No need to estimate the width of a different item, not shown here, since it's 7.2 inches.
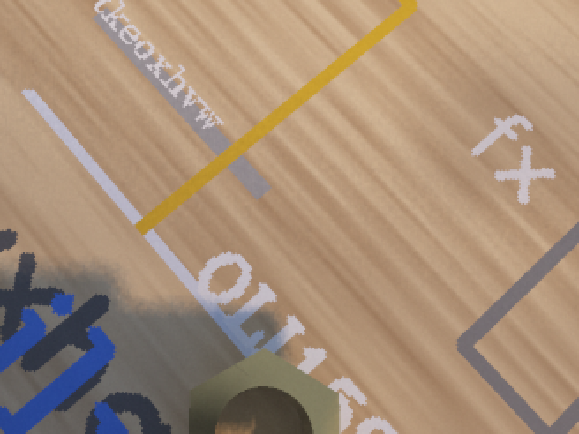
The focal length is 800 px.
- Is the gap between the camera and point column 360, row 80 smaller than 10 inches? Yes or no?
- Yes
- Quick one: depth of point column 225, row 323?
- Around 7.7 inches
